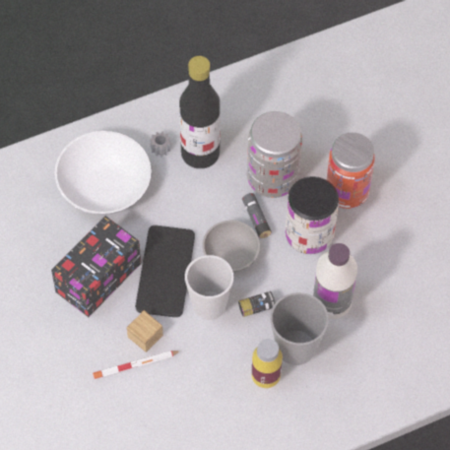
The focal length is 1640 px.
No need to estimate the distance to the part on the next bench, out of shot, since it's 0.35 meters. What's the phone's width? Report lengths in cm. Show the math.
Depth: about 243.3 cm
Edge pixels: (142, 267), (184, 274)
Size in pixels = sqrt((184 - 142)^2 + (274 - 267)^2) = 43 px
Real size = depth * size in pixels / focal length = 243.3 * 43 / 1640 = 6.4 cm
